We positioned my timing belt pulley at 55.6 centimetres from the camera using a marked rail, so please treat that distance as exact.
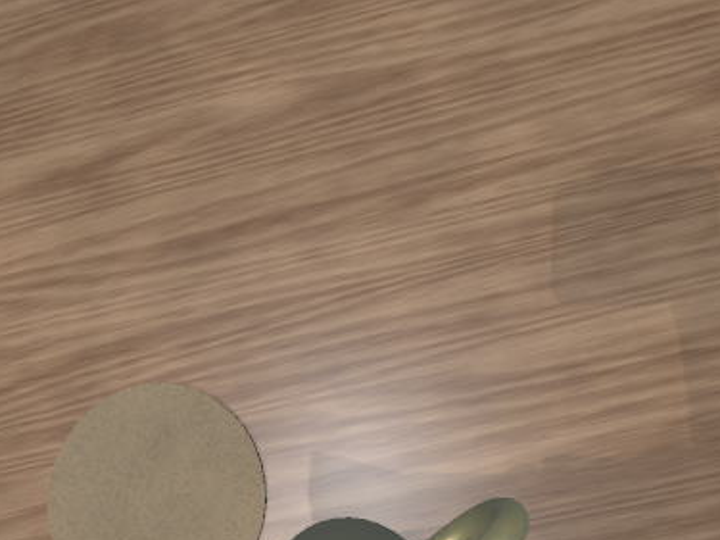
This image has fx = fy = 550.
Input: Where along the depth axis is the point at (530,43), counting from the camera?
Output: 29.7 centimetres
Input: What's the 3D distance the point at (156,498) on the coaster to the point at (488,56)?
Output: 25.9 centimetres
